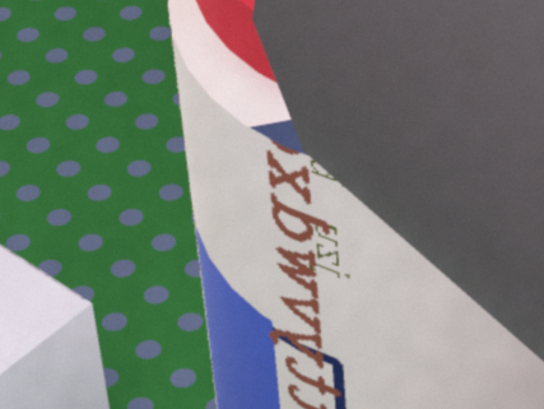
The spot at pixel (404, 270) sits 33.6 cm from the camera.
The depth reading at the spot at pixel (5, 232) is 47.9 cm.
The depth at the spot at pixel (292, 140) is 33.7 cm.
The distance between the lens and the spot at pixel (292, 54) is 24.9 cm.
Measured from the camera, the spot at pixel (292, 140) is 33.7 cm away.
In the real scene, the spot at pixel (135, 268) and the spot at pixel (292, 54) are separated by 23.4 cm, point to point.
